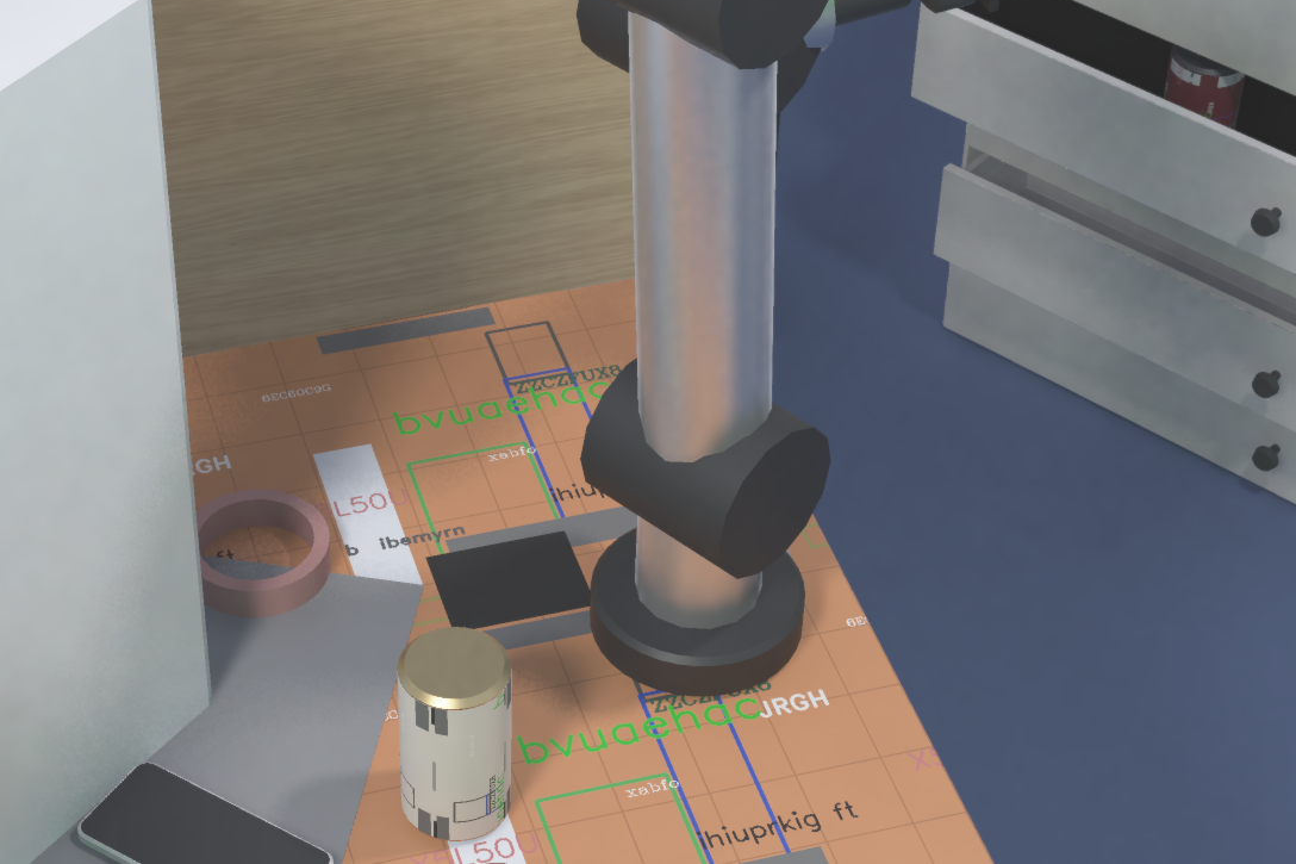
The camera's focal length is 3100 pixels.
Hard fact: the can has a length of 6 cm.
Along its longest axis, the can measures 6 cm.
